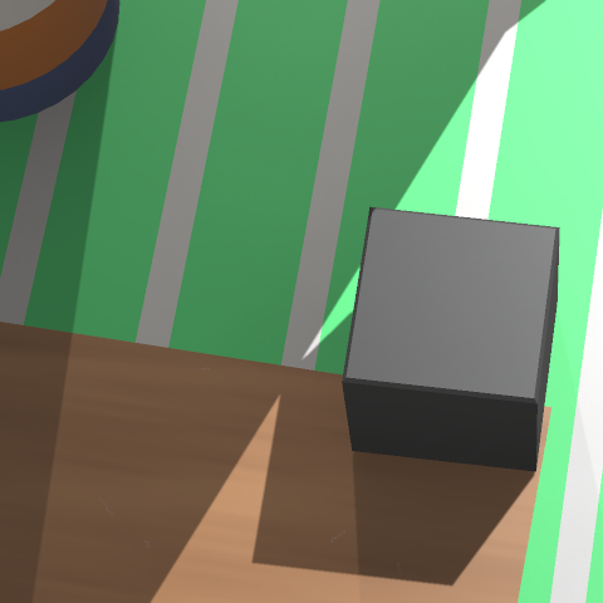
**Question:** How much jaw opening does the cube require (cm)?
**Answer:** 4.2 centimetres

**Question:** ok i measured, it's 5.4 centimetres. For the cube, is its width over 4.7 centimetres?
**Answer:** yes

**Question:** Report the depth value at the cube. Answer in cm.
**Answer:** 74.2 centimetres

